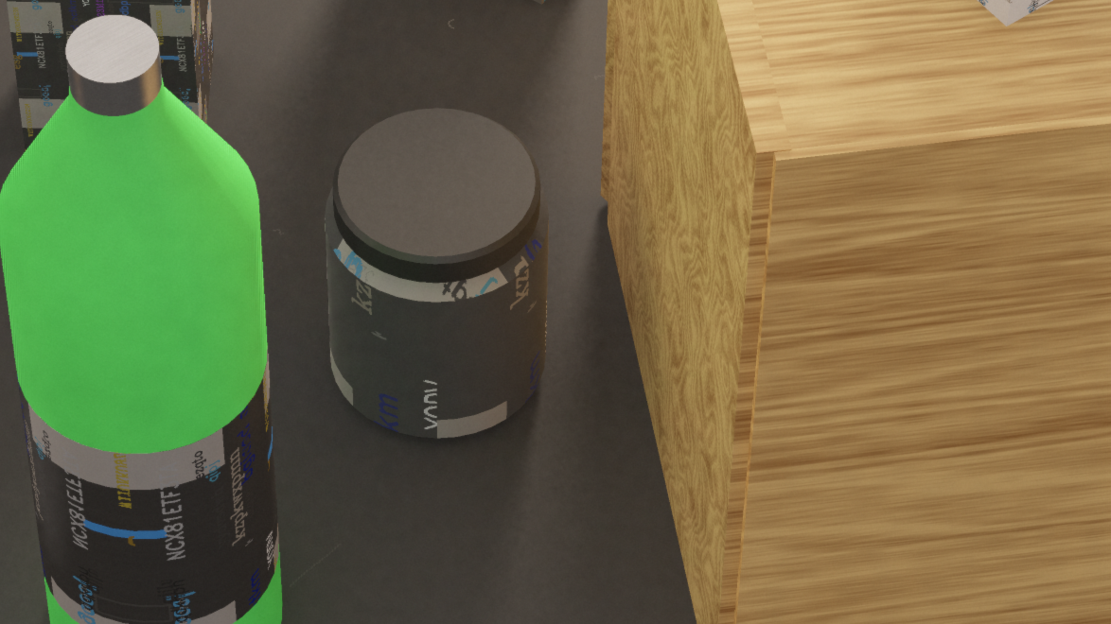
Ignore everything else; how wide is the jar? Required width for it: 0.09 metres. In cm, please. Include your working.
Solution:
Distance from the camera ≈ 156.5 cm
Opposite edges: (326, 272), (547, 272)
Span in pixels = 547 − 326 = 221 px
Focal length ≈ 4110 px
Real span = distance from the camera × span in pixels / focal length = 156.5 × 221 / 4110 = 8.4 cm
